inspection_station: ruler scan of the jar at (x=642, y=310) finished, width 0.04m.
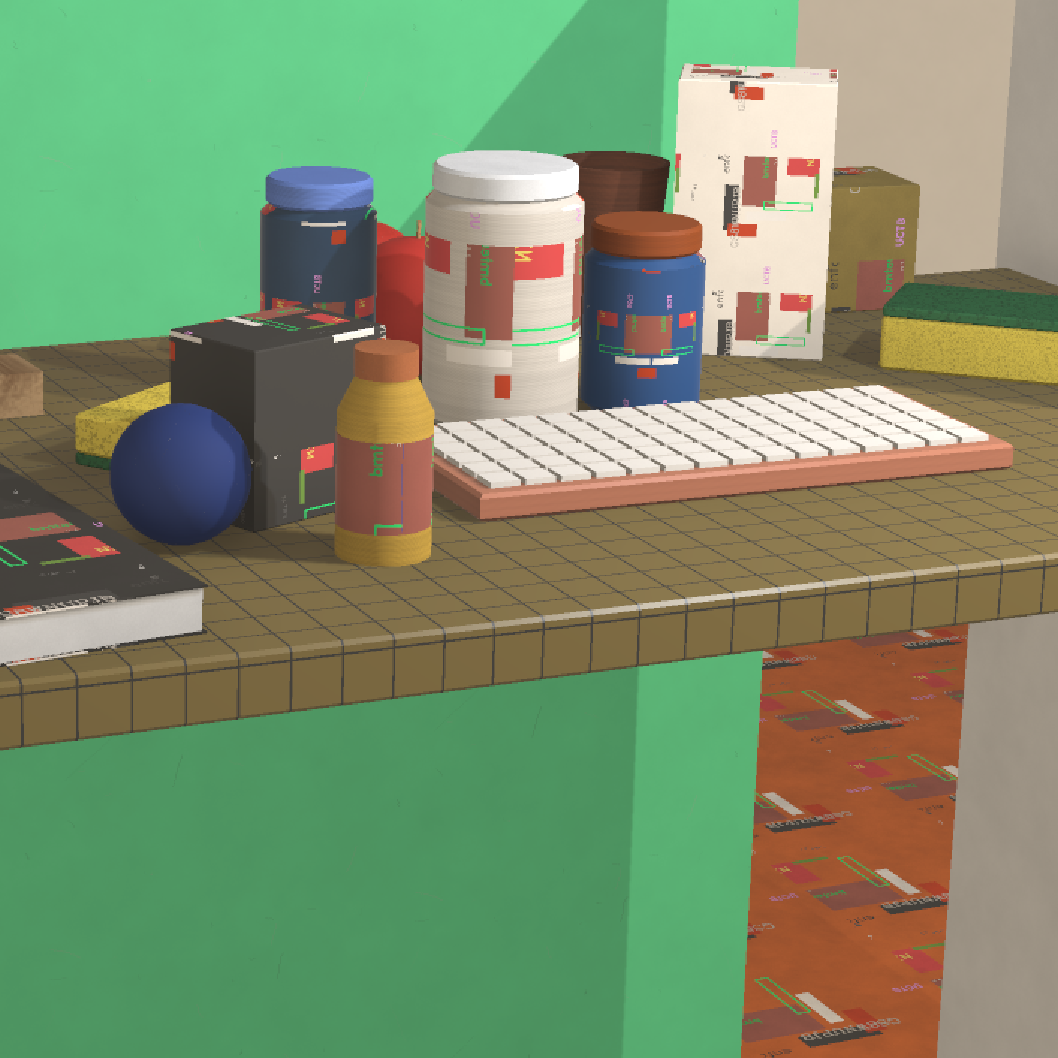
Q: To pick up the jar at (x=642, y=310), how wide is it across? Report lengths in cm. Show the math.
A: Actual size ≈ 4.0 cm (as stated)
No estimate is needed, so the answer is 4.0 cm.
